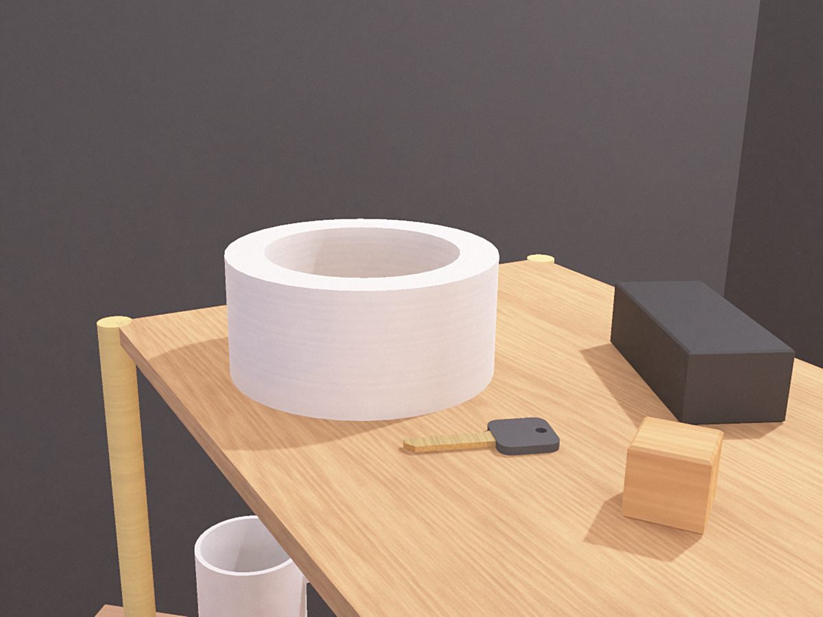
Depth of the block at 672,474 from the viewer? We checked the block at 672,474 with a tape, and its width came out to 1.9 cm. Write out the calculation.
True size ≈ 1.9 cm (as stated)
Endpoints: (625, 466), (717, 483)
Apparent size = √((717 - 625)² + (483 - 466)²) = 94 px
Focal length ≈ 960 px
Distance from the camera = focal length × true size / apparent size = 960 × 1.9 / 94 = 19.4 cm
